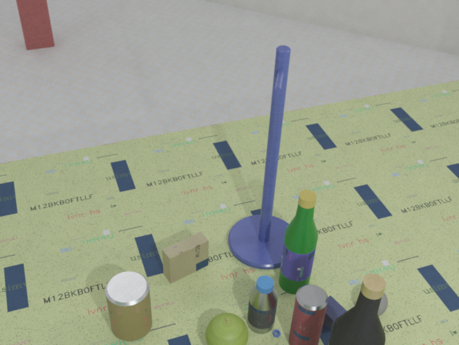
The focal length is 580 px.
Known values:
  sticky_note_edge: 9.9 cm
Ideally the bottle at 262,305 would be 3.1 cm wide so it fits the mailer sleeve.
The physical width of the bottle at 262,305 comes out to 4.9 cm.
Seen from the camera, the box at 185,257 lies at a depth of 110.6 cm.
